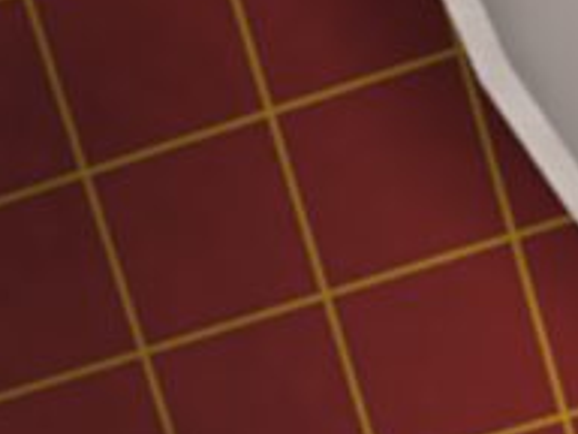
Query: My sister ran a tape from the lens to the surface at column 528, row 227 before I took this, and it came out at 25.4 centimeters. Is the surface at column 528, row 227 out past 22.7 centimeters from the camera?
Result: yep
